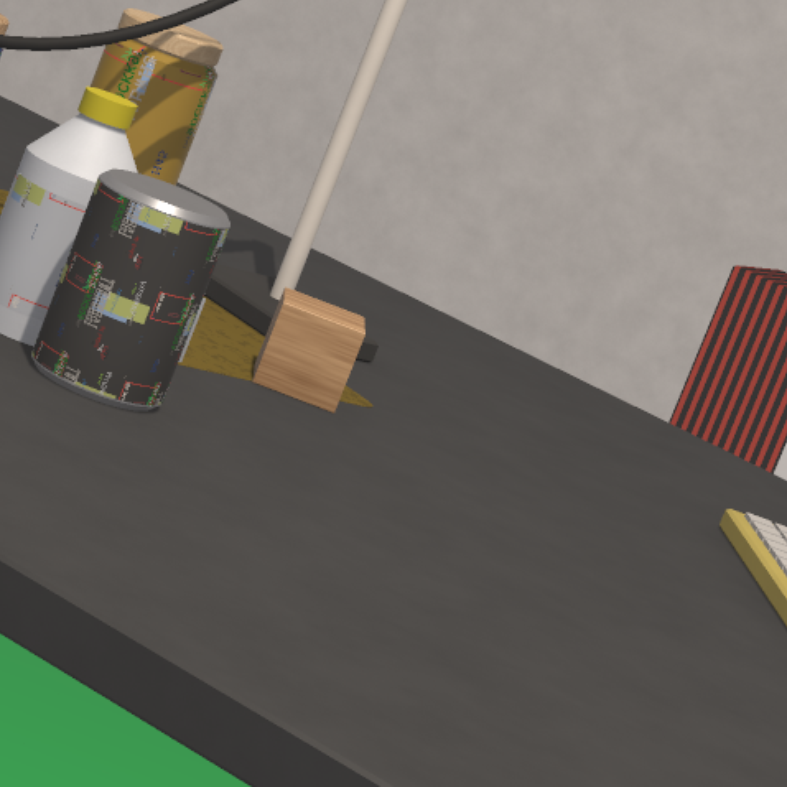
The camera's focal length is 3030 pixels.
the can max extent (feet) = 0.4
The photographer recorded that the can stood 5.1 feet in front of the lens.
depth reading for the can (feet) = 5.1
